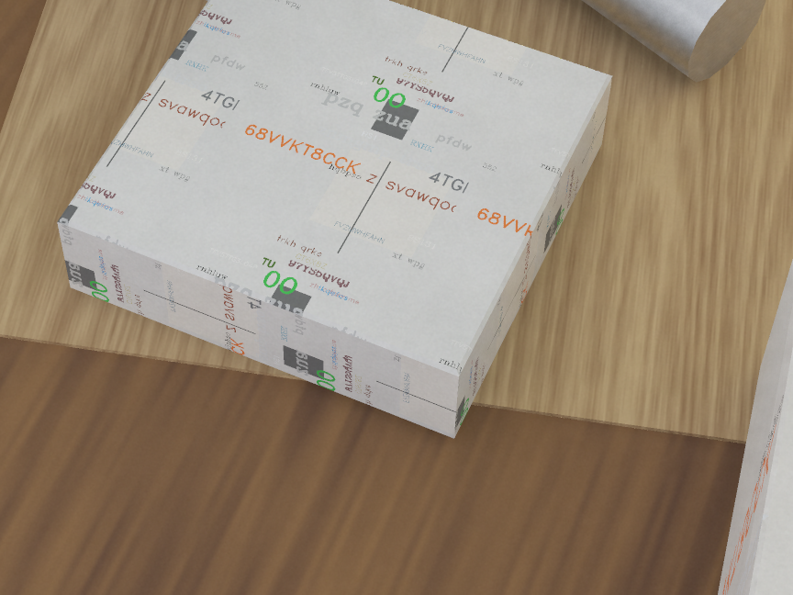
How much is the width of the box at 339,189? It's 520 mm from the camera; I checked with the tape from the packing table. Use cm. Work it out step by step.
Distance from the camera ≈ 52.0 cm (as stated)
Edge pixels: (139, 102), (542, 261)
Size in the image = sqrt((542 - 139)^2 + (261 - 102)^2) = 433 px
Focal length ≈ 2020 px
Physical size = distance from the camera * size in the image / focal length = 52.0 * 433 / 2020 = 11.1 cm
